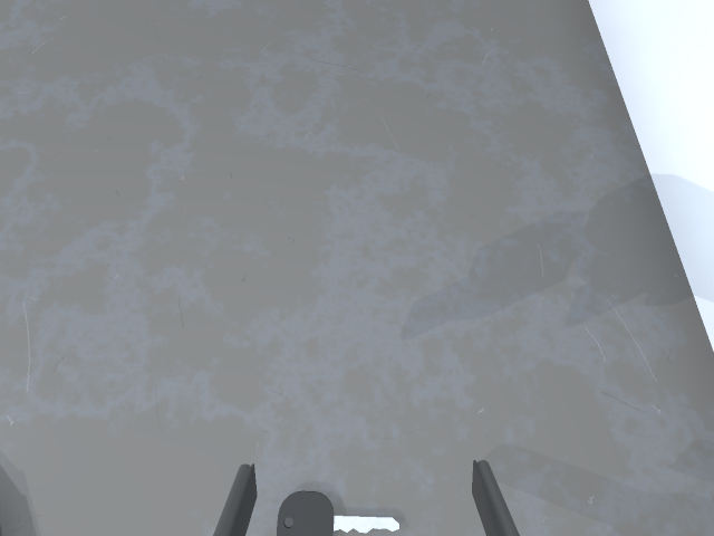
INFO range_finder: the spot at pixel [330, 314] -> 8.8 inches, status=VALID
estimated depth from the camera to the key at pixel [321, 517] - 7.2 inches
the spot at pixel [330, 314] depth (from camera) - 8.8 inches
